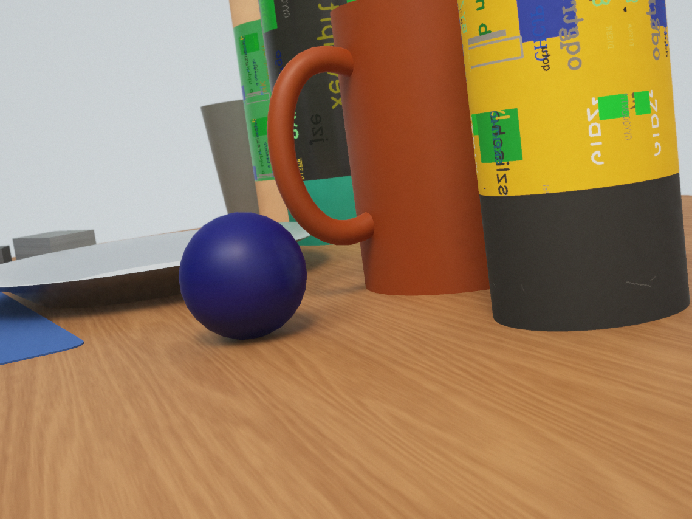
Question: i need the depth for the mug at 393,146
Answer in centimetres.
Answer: about 34.2 cm

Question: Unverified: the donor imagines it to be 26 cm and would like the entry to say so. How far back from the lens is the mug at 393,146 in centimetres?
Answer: about 34.2 cm

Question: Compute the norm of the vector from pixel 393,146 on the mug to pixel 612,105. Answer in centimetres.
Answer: about 10.7 cm

